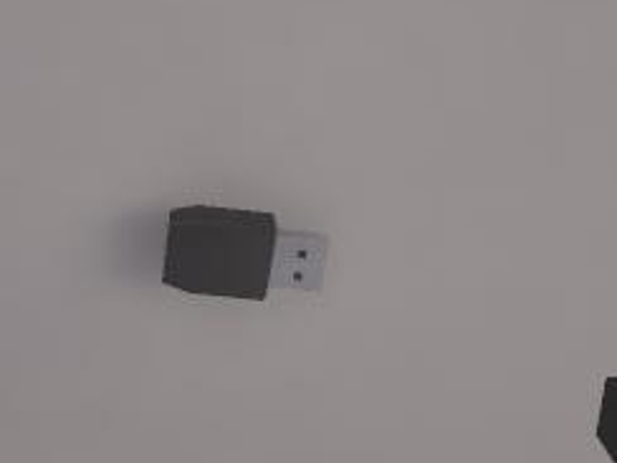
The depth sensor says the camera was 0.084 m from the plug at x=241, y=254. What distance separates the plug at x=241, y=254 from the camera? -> 0.084 m
